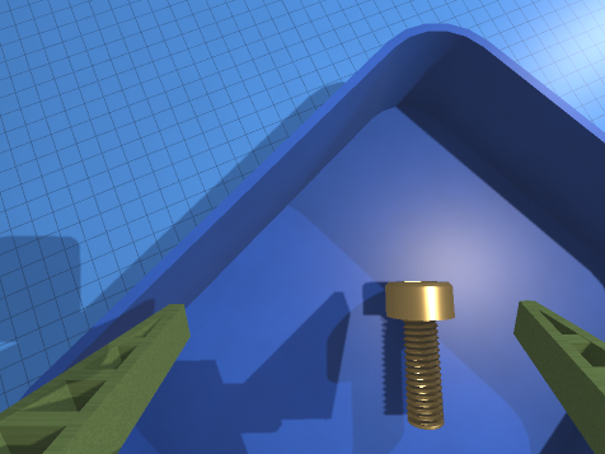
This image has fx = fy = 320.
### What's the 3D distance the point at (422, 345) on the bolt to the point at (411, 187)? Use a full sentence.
Taking depth into account, the point at (422, 345) on the bolt and the point at (411, 187) are 99 mm apart.

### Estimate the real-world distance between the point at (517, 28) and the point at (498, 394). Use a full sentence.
A straight line from the point at (517, 28) to the point at (498, 394) would be 263 mm long.

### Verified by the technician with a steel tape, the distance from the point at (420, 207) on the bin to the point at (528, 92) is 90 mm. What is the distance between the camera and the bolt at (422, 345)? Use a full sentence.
The distance from the camera to the bolt at (422, 345) is 173 mm.

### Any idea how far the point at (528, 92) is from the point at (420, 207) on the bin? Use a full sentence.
The Euclidean distance from the point at (420, 207) on the bin to the point at (528, 92) measures 90 mm.

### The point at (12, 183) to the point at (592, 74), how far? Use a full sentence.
The direct distance between the point at (12, 183) and the point at (592, 74) works out to 417 mm.

